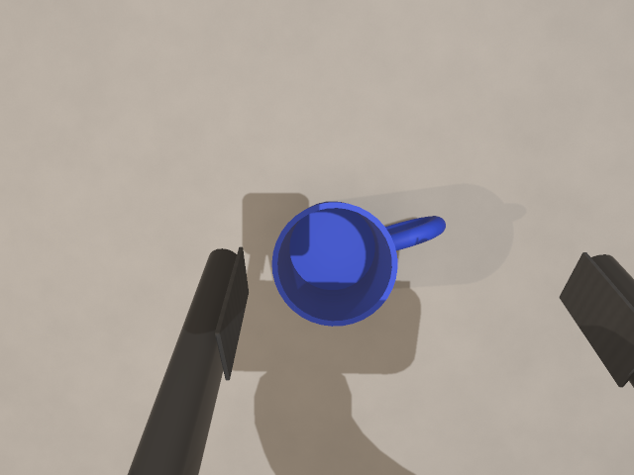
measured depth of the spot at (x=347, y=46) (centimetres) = 26.8
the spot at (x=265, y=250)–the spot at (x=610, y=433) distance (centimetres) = 29.2
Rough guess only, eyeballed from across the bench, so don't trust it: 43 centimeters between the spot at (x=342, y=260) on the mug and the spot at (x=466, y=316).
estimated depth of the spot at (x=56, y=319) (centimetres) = 29.2
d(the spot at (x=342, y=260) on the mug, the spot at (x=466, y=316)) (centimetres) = 10
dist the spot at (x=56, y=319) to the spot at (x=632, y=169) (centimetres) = 43
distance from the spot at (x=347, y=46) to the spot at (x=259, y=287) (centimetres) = 18.1
